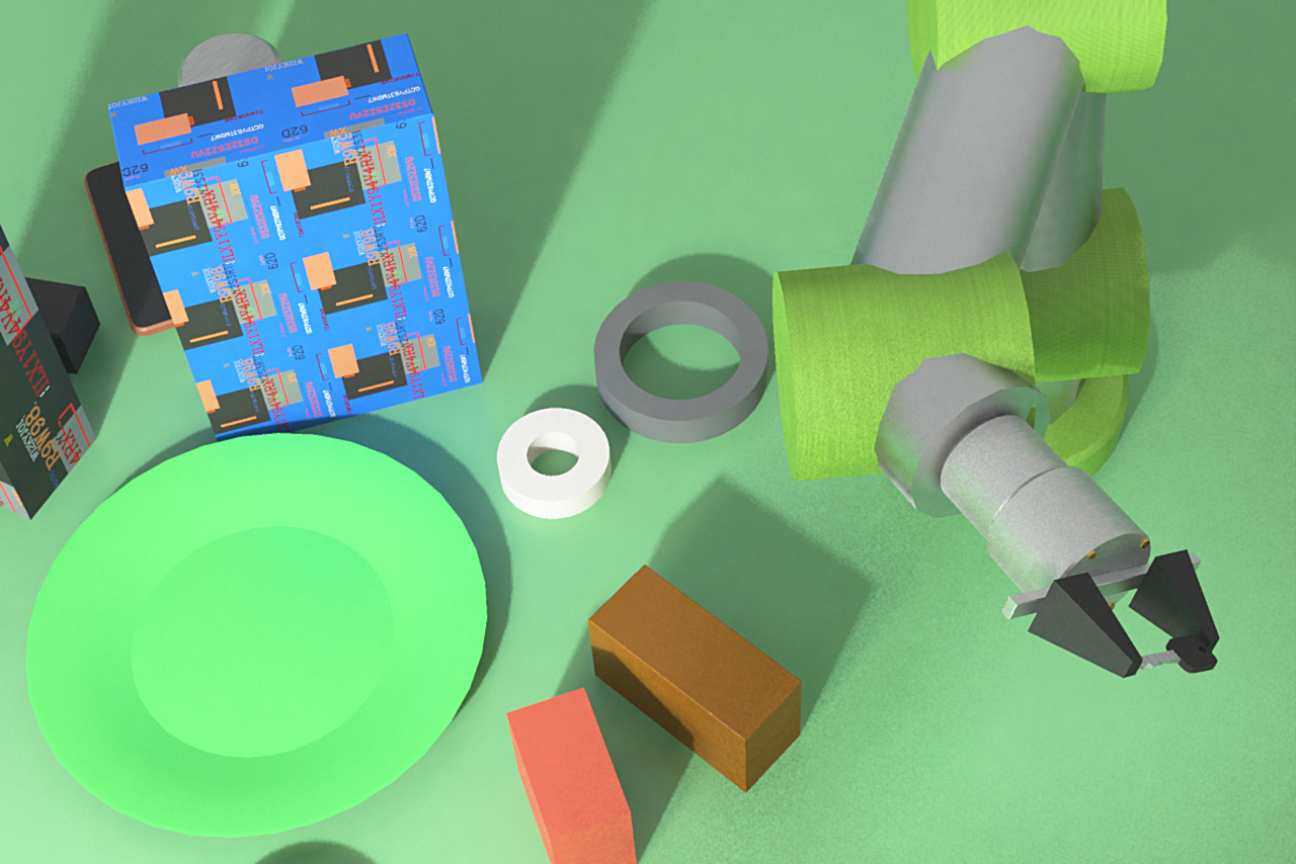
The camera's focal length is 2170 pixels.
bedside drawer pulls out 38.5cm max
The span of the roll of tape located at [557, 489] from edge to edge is 6.7cm.
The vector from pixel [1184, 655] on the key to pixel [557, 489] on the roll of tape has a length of 43.9cm.
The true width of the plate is 26.2cm.
